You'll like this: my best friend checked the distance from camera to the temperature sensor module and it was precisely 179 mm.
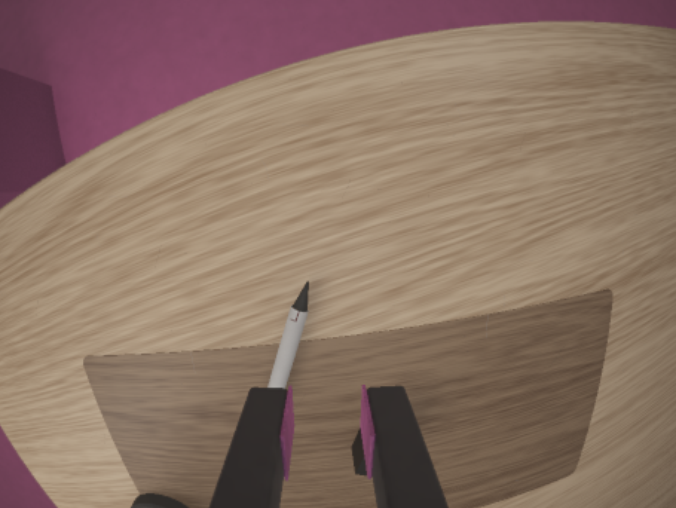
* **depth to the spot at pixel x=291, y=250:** 268 mm
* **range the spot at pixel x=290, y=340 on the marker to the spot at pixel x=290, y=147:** 145 mm
